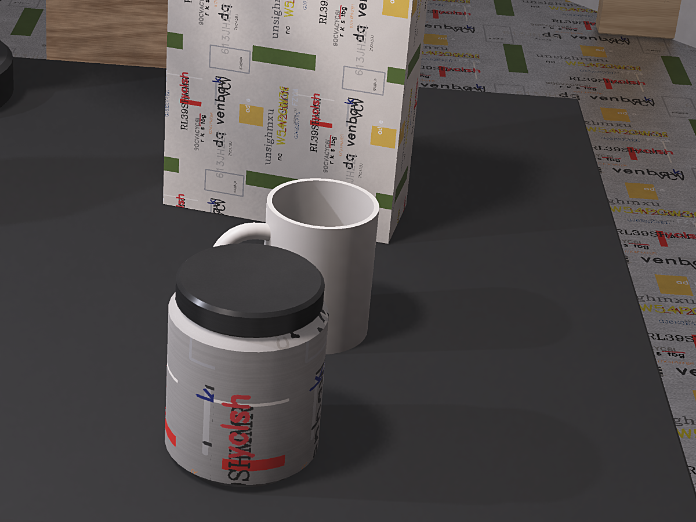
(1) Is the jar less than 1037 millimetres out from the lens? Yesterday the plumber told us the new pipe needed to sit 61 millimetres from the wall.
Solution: yes
